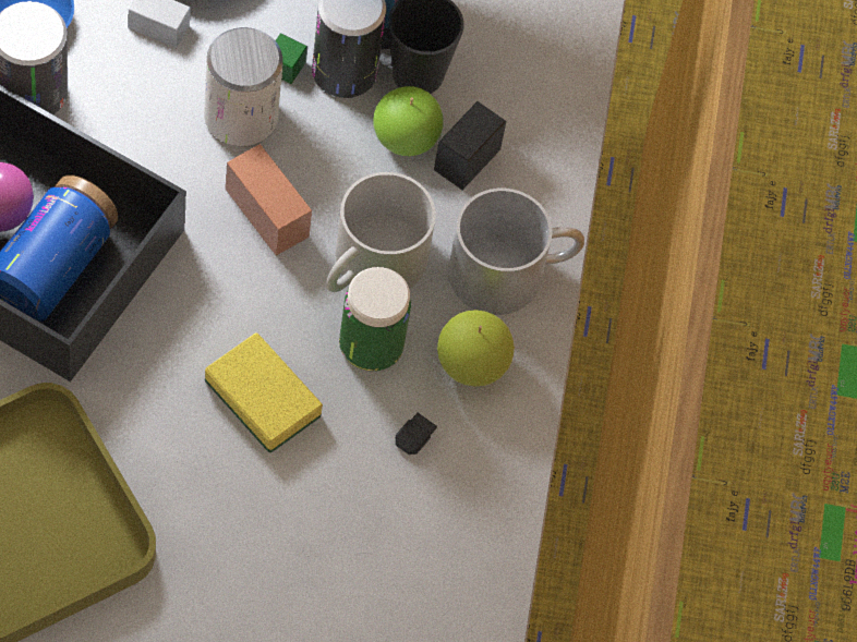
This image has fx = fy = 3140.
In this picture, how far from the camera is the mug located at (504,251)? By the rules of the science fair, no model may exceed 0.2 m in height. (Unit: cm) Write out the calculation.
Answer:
Actual size ~ 11.8 cm
Edge pixels: (456, 295), (542, 207)
Apparent size = sqrt((542 - 456)**2 + (295 - 207)**2) = 123 px
Depth = focal length * actual size / apparent size = 3140 * 11.8 / 123 = 301.2 cm
